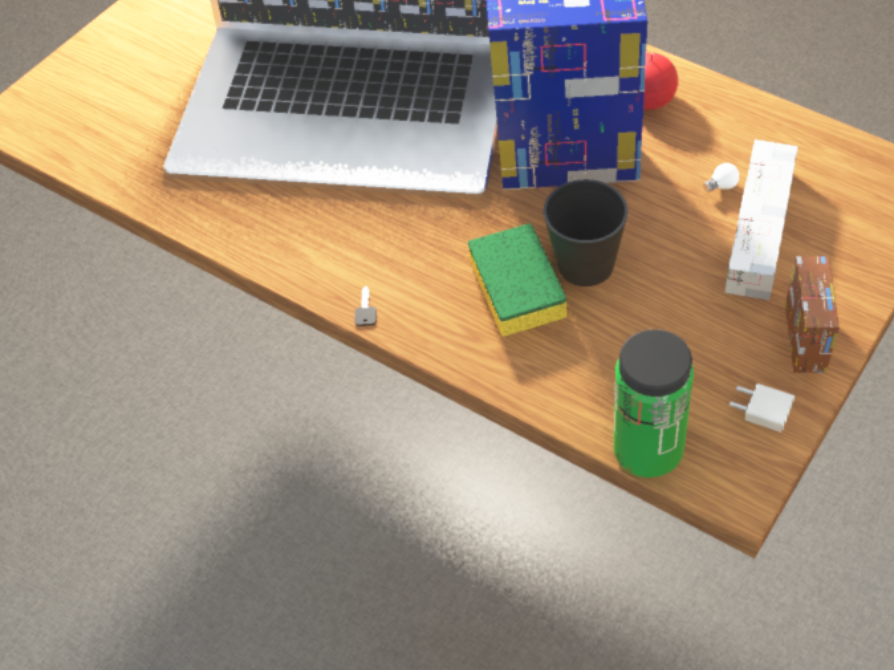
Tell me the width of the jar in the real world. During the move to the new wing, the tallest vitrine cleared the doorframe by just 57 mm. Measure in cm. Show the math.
Depth ≈ 97.0 cm
Edges: (614, 401), (688, 405)
Size in the image = √((688 - 614)² + (405 - 401)²) = 74 px
Focal length ≈ 1180 px
Physical size = depth · size in the image / focal length = 97.0 · 74 / 1180 = 6.1 cm
